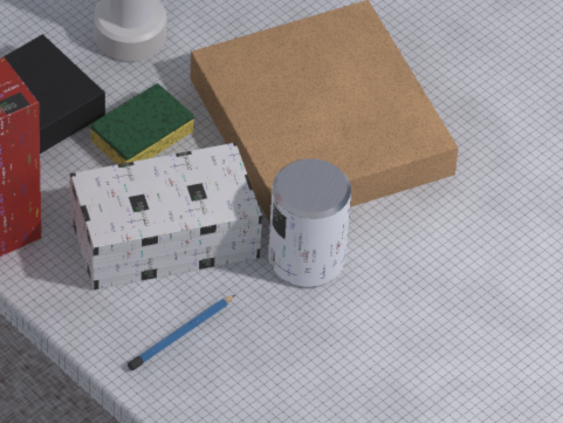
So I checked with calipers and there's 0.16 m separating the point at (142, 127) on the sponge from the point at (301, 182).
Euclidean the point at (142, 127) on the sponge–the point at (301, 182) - 0.16 m
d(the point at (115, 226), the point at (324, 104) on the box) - 0.2 m
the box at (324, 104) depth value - 2.46 m
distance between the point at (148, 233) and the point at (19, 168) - 0.1 m
